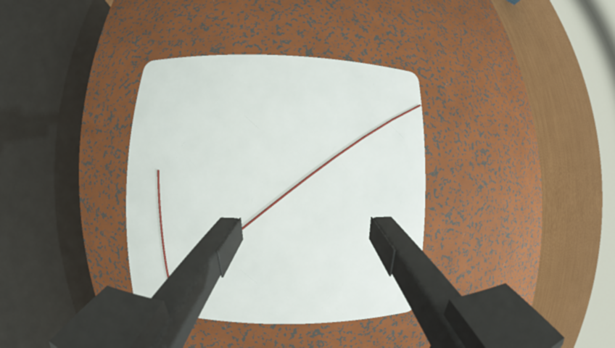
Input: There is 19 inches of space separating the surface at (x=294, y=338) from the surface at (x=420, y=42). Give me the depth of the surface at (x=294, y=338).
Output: Depth: 10.7 inches.
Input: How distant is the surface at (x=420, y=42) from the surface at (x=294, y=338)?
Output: The stated value is 19 inches.
